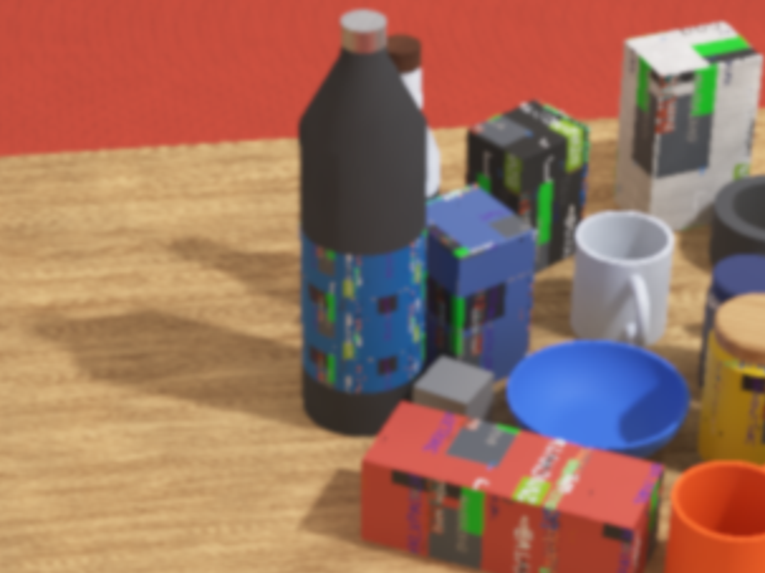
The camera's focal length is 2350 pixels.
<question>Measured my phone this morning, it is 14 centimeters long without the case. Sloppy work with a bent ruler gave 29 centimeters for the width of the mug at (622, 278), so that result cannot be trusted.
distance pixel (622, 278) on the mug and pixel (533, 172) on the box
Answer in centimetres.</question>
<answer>approx 12 centimeters</answer>
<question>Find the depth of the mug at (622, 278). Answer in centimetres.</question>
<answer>About 175 centimeters from the camera.</answer>
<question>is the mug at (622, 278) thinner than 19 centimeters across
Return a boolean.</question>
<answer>True</answer>
